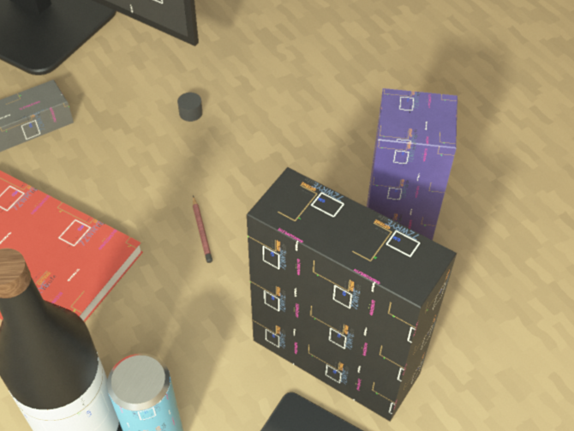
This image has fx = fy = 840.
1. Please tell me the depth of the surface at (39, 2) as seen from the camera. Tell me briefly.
1160 mm or so.
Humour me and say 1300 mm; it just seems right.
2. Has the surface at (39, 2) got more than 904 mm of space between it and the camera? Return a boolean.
true
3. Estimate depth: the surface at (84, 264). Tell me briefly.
Close to 911 mm.
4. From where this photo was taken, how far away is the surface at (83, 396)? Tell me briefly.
680 mm.
